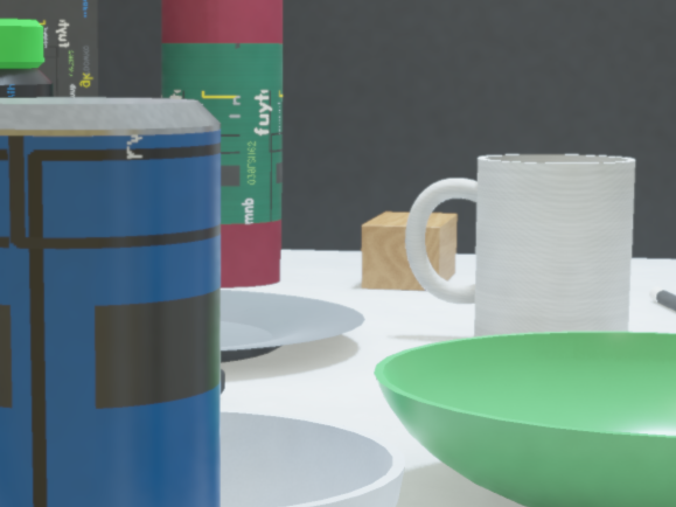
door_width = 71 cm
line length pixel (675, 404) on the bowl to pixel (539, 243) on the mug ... 21.7 cm
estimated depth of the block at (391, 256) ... 106.1 cm
